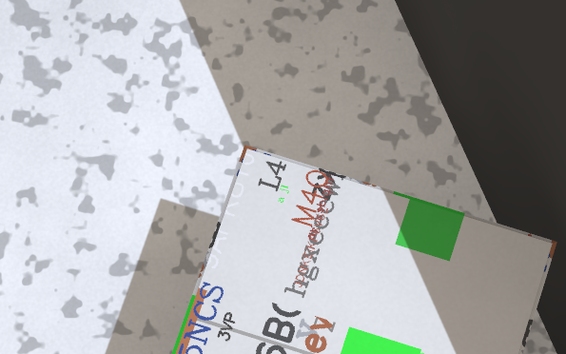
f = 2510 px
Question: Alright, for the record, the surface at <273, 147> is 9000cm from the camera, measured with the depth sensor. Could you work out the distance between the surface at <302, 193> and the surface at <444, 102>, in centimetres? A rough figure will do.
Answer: 9cm

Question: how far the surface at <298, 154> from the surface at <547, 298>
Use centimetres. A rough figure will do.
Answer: 7cm

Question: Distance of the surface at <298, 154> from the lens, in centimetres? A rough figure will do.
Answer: 55cm

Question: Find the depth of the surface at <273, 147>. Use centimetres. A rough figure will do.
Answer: I think there's been a mix-up: it looks like 55cm, not 9000cm.

